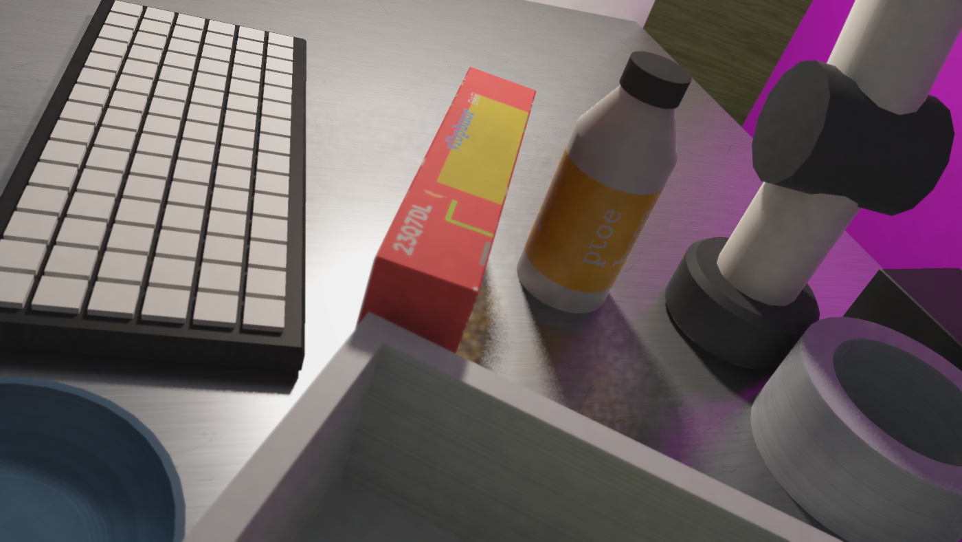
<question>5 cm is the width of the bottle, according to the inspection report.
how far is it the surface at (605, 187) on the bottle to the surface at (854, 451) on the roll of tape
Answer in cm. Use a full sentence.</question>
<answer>The vector from the surface at (605, 187) on the bottle to the surface at (854, 451) on the roll of tape has a length of 15.5 cm.</answer>
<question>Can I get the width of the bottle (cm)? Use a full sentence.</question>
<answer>Edge to edge, the bottle spans 5 cm.</answer>
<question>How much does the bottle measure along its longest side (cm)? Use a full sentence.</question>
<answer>The span of the bottle along its longest direction is 13.4 cm.</answer>
